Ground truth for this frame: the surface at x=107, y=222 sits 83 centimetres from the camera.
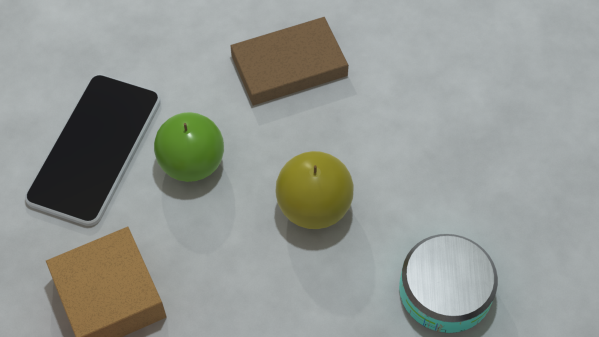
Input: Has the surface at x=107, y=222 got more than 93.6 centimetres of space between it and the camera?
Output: no
